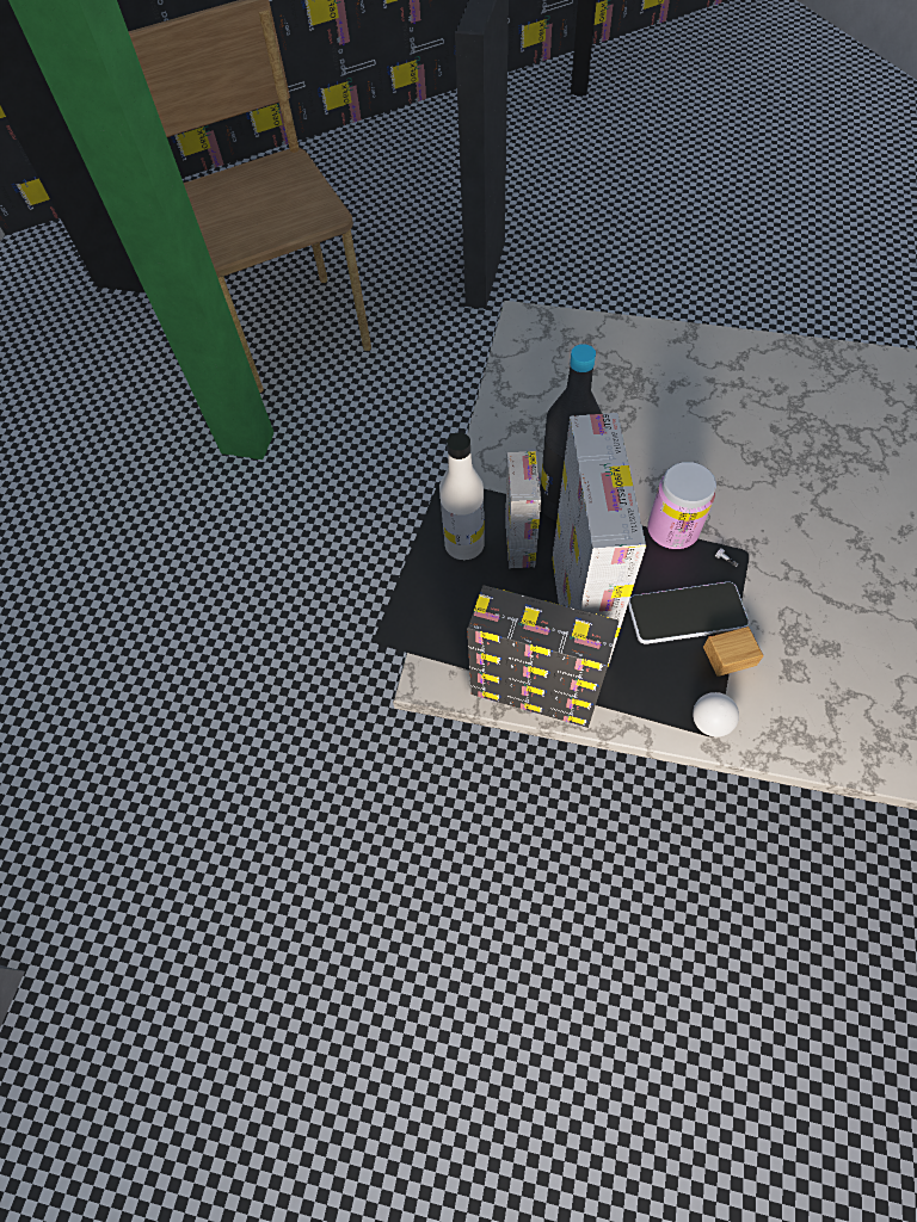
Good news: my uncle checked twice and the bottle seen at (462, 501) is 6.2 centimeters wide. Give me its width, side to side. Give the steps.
Actual size = 6.2 cm, as given
No estimate is needed, so the answer is 6.2 cm.
